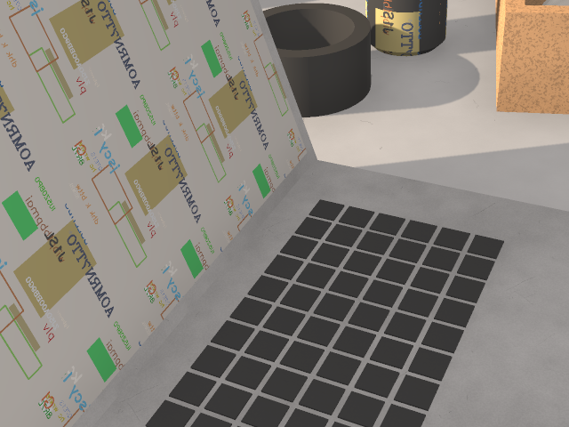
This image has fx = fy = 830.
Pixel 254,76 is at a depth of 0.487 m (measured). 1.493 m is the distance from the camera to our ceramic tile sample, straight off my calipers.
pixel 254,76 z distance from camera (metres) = 0.487
